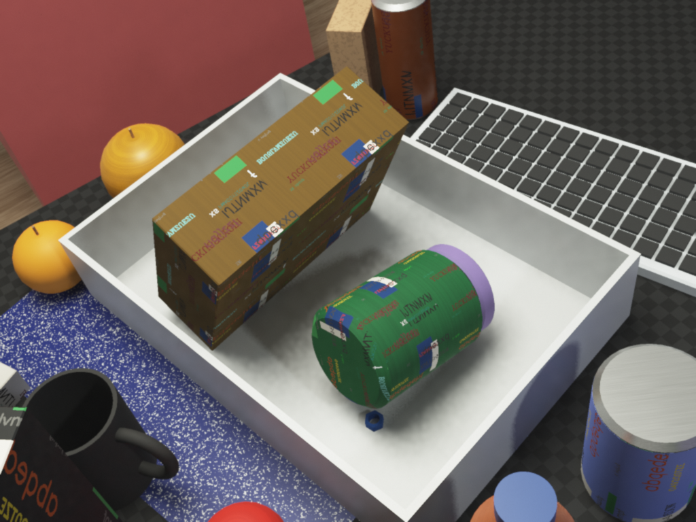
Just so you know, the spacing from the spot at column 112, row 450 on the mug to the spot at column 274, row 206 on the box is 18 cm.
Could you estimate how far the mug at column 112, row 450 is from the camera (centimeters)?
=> 52.1 cm
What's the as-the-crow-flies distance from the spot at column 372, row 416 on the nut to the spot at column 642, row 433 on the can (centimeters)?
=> 19.1 cm
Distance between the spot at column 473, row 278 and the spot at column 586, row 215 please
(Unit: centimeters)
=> 14.1 cm
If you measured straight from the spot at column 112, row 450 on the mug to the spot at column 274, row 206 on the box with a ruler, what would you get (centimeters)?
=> 18 cm
